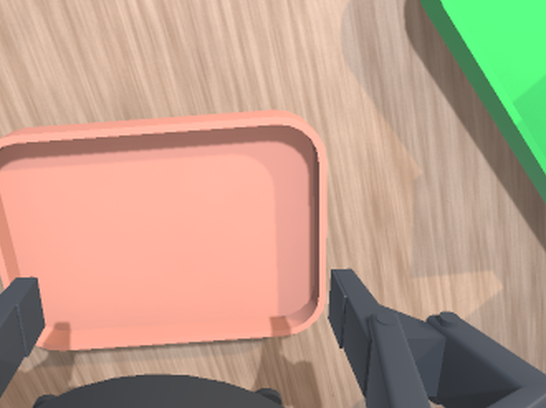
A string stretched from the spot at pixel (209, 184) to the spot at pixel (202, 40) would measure 2.3 in.
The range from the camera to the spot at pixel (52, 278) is 7.8 in.
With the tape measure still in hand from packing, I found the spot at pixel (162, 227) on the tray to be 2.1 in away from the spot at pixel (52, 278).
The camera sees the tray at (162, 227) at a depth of 7.2 in.
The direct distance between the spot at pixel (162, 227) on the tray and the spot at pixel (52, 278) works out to 2.1 in.
